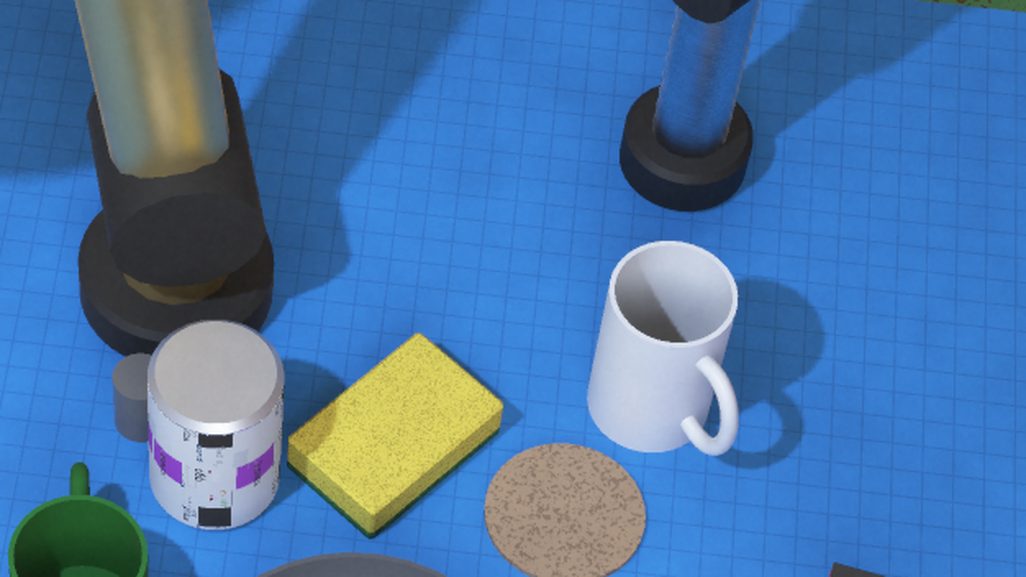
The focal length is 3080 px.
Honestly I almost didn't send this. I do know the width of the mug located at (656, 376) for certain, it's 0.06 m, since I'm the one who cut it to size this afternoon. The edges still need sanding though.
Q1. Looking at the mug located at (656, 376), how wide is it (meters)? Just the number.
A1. 0.06

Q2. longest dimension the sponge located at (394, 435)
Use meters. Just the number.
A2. 0.09

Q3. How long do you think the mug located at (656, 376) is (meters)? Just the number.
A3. 0.1

